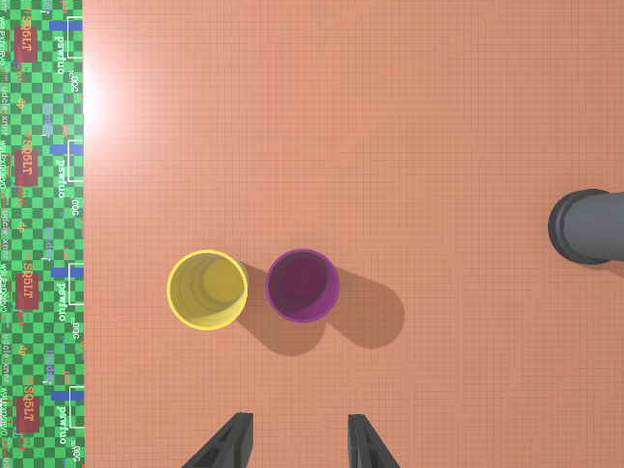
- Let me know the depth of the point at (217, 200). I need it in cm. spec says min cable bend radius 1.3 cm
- 53.5 cm
